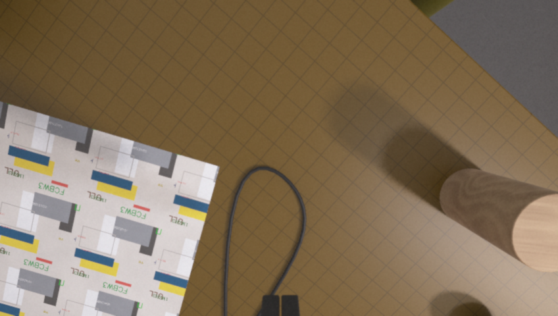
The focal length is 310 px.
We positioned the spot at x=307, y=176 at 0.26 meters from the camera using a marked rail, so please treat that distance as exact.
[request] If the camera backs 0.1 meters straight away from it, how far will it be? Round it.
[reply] 0.36 meters
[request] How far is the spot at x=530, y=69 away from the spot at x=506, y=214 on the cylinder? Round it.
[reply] 1.12 meters
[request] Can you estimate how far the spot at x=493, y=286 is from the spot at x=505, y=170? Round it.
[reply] 0.1 meters
